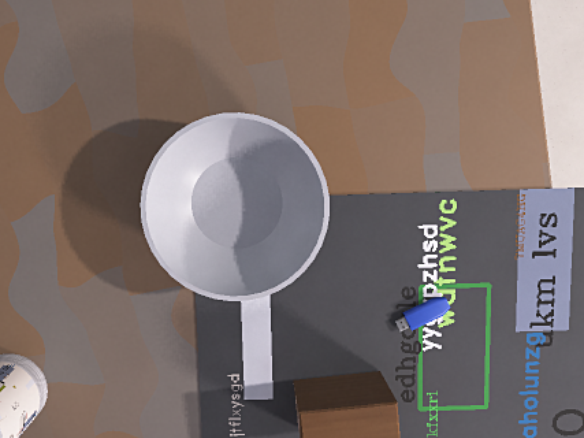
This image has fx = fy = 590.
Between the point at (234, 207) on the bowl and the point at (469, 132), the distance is 0.155 meters.
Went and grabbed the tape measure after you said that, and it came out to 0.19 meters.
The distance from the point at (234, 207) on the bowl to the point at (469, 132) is 0.19 meters.
